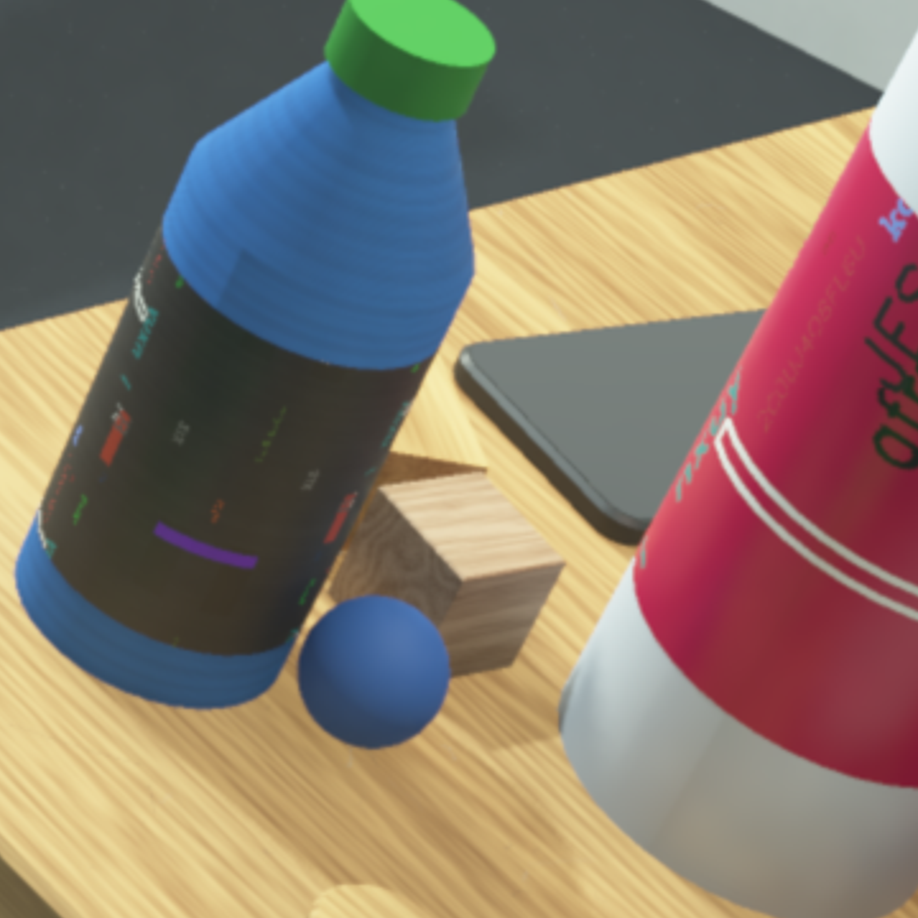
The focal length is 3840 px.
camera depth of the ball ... 78.2 centimeters.
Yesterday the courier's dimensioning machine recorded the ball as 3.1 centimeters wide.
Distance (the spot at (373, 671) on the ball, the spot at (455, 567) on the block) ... 4.1 centimeters.
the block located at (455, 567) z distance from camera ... 81.7 centimeters.
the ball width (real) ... 3.1 centimeters.
